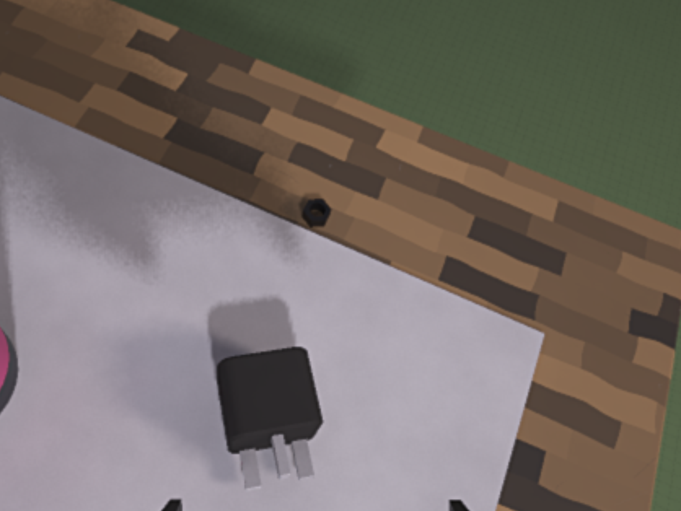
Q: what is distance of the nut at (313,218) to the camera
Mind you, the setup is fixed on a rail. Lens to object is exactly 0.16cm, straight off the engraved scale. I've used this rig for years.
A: That 0.16cm doesn't fit this picture. I'd estimate 32.5cm.
